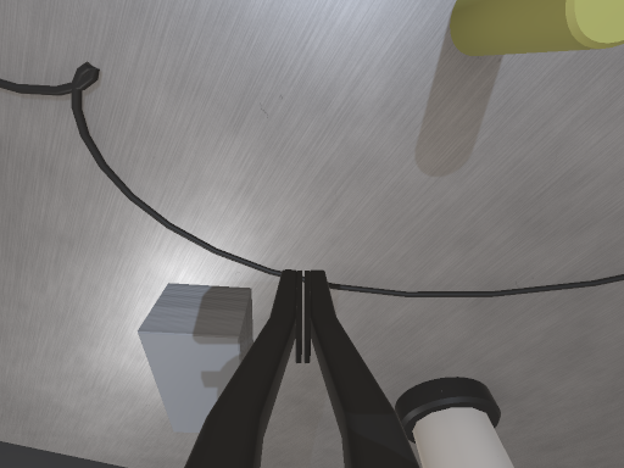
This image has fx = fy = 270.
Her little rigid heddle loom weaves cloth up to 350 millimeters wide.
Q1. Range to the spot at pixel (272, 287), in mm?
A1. 185 millimeters.

